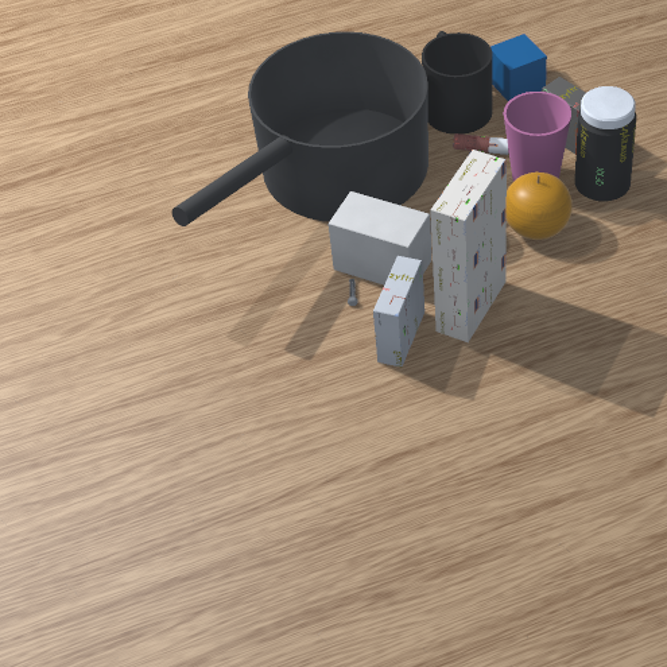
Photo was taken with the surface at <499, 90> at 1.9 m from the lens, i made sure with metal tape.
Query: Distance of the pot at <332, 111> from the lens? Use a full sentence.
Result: Relative to the camera, the pot at <332, 111> sits at a depth of 1.9 m.
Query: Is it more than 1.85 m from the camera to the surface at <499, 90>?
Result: yes
